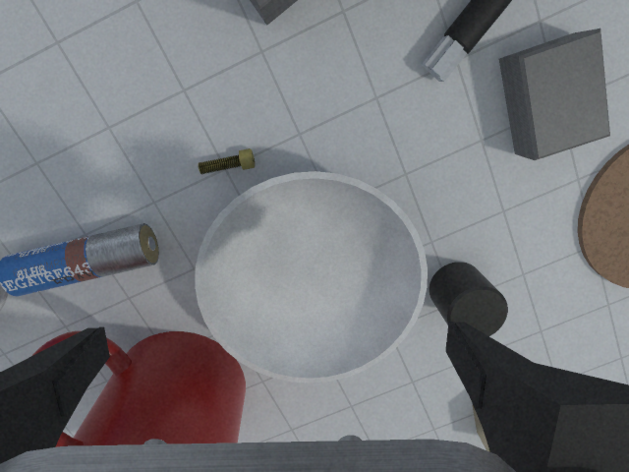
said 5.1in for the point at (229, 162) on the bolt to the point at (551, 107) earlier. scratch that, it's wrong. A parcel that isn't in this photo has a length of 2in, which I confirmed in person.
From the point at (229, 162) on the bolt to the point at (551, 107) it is 5.7in.
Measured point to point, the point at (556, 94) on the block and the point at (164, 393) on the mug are 8.5in apart.
